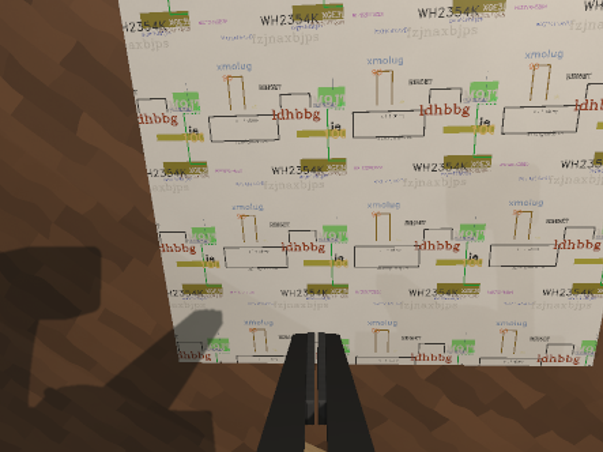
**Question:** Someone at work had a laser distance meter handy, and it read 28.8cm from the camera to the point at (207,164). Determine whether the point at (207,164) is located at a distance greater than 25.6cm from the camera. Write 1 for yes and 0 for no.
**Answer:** 1

